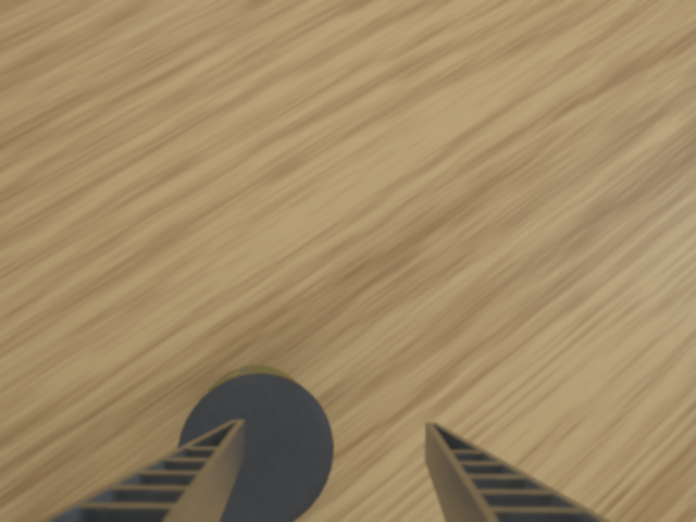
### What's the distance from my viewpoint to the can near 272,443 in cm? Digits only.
25.8

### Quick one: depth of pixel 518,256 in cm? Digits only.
41.5

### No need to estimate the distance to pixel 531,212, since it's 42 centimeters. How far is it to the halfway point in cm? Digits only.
21

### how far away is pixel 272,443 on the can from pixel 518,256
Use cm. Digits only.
24.4

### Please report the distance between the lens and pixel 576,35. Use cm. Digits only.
45.2

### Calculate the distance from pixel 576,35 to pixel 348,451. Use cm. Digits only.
38

